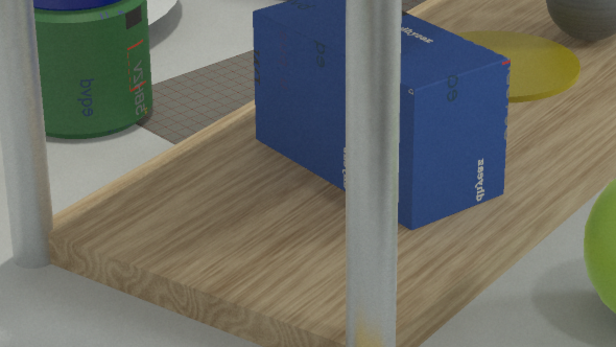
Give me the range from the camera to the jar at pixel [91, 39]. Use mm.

920

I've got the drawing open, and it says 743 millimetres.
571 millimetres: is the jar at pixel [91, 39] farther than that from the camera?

Yes

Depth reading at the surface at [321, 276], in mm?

628

